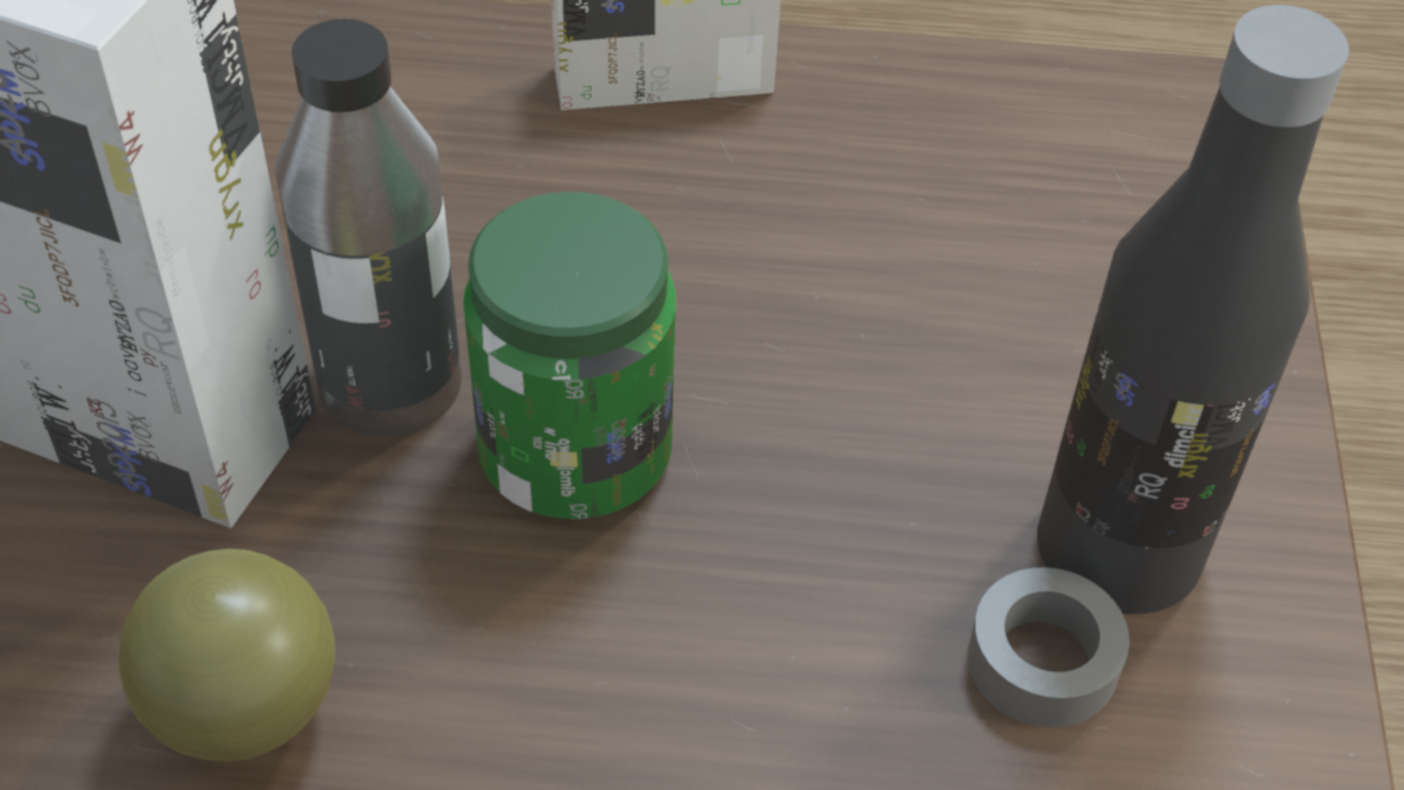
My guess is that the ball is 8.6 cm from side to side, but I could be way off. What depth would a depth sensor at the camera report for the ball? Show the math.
Real span: about 6.5 cm
Opposite edges: (119, 655), (334, 655)
Span in pixels = 334 - 119 = 215 px
Focal length: about 1910 px
Distance from the camera = focal length * real span / span in pixels = 1910 * 6.5 / 215 = 57.7 cm
